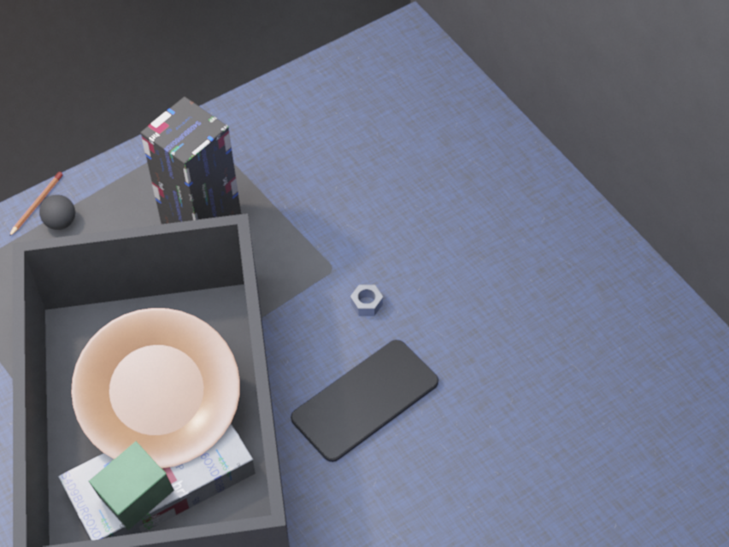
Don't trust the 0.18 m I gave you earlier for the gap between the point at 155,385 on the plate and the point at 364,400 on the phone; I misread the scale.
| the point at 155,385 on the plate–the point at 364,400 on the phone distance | 0.23 m |
